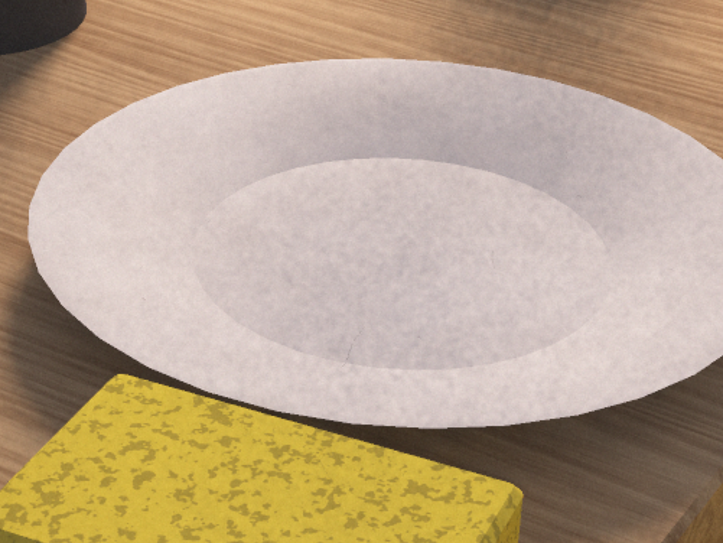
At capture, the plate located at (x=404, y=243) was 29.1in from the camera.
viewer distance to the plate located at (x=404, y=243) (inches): 29.1
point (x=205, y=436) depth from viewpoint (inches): 22.1
